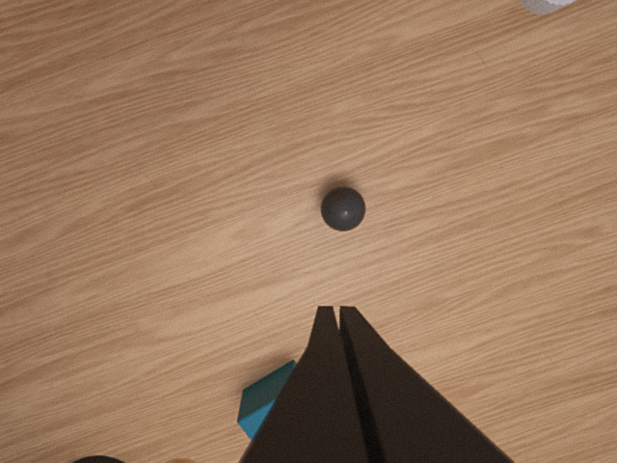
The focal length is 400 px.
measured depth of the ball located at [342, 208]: 33 centimetres
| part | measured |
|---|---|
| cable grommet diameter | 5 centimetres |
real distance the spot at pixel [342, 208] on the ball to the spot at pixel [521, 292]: 21 centimetres
